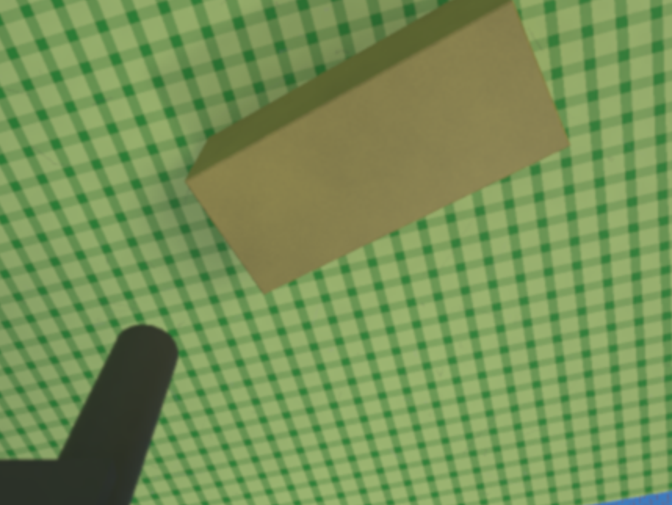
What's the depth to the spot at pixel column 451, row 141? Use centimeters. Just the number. 16.9
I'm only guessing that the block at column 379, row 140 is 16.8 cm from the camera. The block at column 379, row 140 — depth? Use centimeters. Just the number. 16.9
